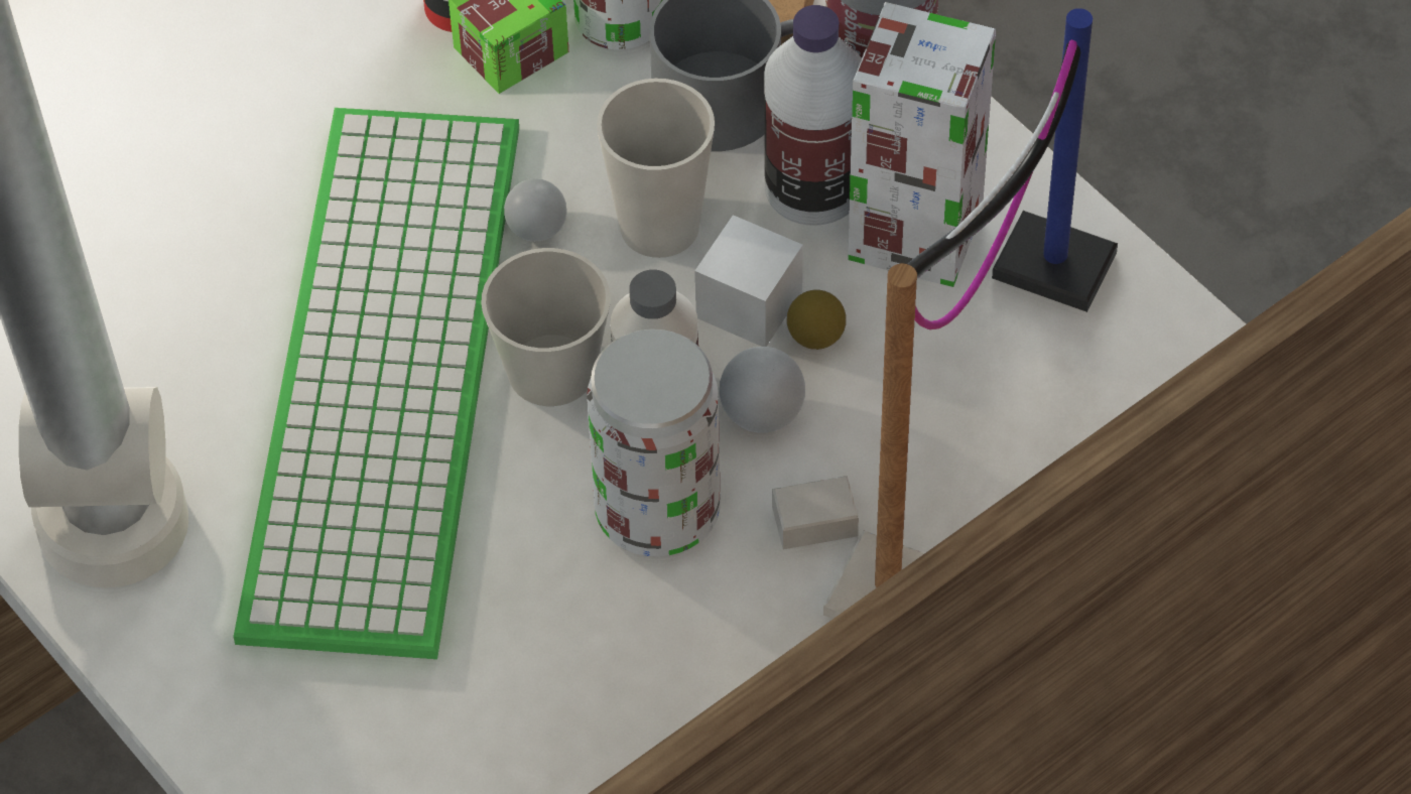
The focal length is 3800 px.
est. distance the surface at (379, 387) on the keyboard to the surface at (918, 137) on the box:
1.3 ft.
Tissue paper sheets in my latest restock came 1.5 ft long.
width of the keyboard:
0.4 ft.
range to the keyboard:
8.3 ft.
